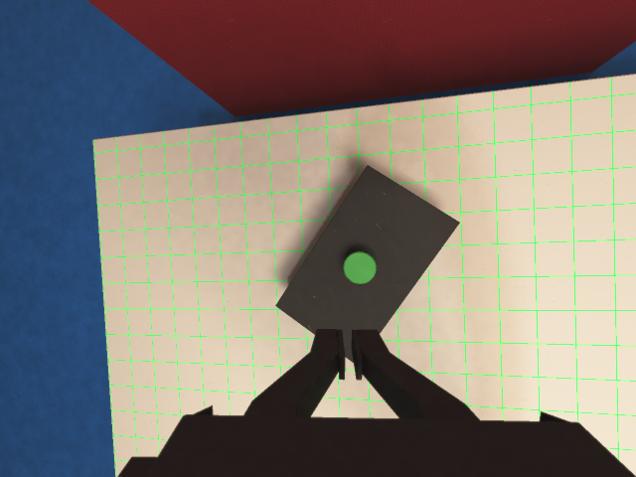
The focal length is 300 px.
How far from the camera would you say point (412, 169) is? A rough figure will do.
46 cm.

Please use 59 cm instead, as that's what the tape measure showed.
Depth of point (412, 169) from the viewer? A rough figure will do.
59 cm.

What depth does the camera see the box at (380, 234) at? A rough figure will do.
51 cm.

